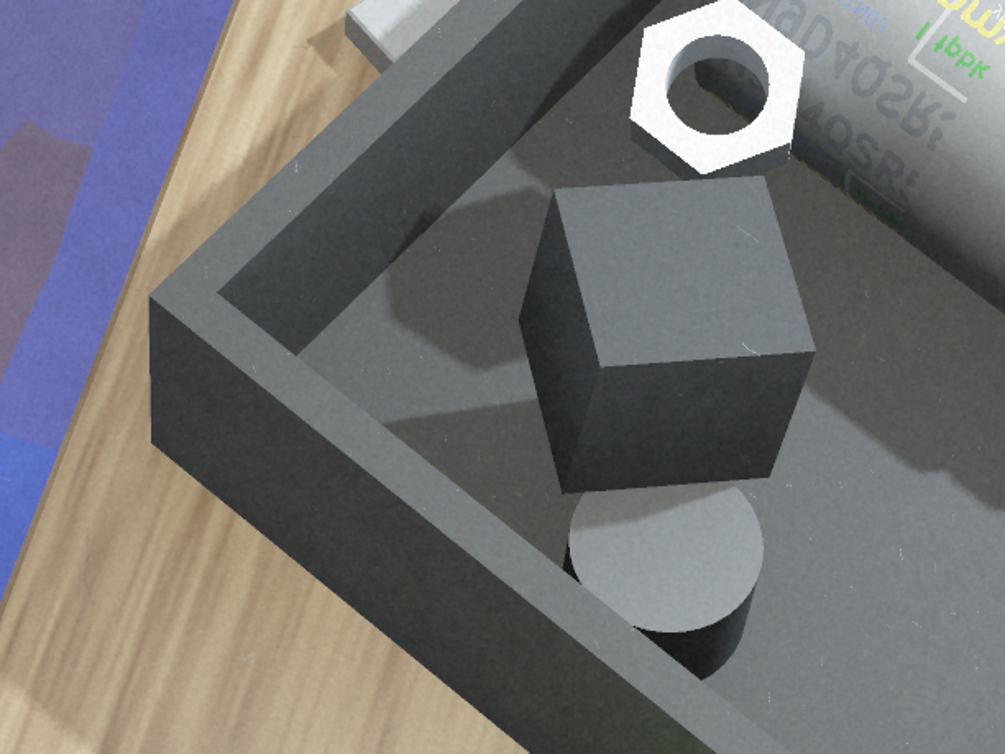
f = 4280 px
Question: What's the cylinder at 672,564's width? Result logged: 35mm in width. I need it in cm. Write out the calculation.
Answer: True size = 3.5 cm (from the question)
No estimate is needed, so the answer is 3.5 cm.
